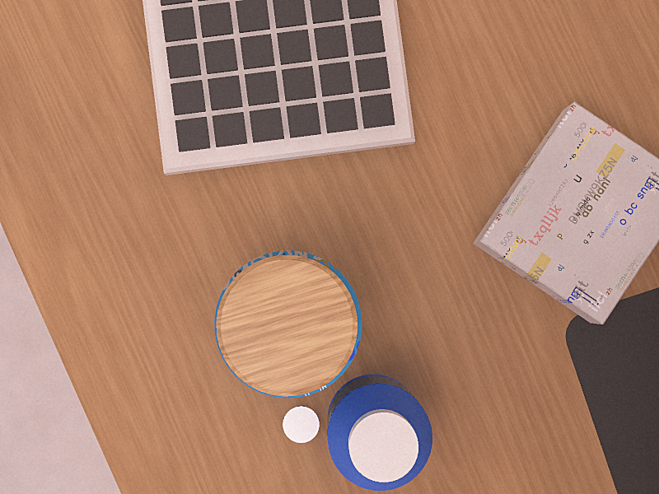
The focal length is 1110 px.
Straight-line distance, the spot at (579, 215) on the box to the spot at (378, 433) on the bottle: 6 in.
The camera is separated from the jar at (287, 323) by 18 in.
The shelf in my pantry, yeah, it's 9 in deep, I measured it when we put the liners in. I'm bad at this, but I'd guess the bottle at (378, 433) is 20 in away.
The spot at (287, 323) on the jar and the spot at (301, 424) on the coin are 5 in apart.
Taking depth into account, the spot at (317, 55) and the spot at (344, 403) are 7 in apart.
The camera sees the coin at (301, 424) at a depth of 23 in.
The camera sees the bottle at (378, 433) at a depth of 19 in.
